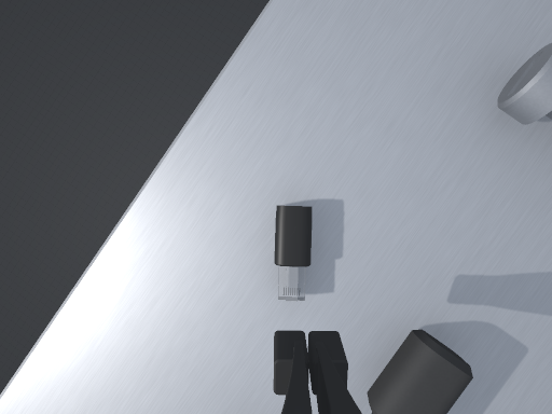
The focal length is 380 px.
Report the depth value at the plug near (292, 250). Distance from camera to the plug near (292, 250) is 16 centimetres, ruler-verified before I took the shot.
16 centimetres.

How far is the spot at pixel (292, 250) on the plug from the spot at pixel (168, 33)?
About 109.7 centimetres.

